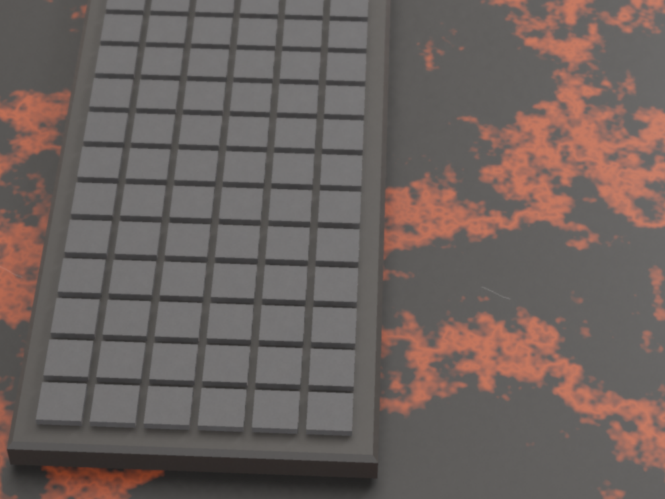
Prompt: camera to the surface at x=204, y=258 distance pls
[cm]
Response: 68.5 cm.

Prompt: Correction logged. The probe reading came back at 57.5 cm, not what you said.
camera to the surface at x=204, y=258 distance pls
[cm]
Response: 57.5 cm.

